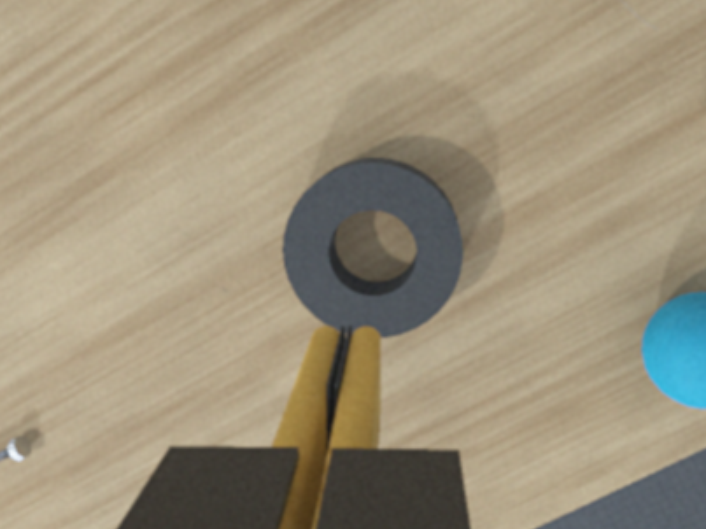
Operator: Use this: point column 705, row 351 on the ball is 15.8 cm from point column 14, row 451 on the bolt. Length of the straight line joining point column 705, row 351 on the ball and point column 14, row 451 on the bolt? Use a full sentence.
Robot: A string stretched from point column 705, row 351 on the ball to point column 14, row 451 on the bolt would measure 15.8 cm.
